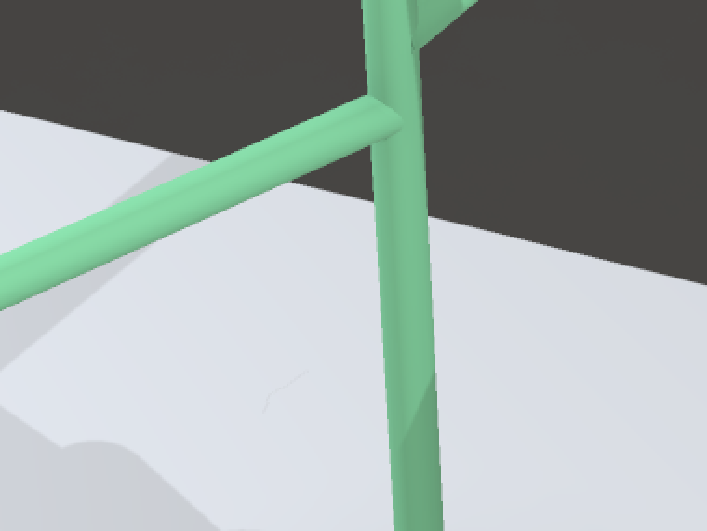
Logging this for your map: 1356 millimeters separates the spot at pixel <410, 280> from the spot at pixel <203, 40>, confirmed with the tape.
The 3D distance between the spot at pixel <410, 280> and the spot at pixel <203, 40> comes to 1356 millimeters.
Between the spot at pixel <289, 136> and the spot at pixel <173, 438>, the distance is 304 millimeters.
